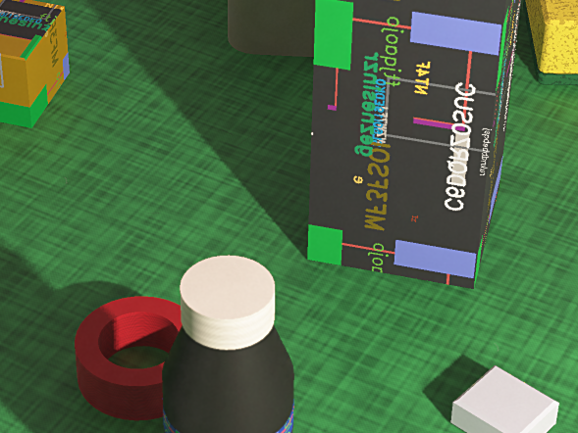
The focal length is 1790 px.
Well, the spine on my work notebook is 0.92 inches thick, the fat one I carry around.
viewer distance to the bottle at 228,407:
23 inches
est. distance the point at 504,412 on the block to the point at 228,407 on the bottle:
6 inches
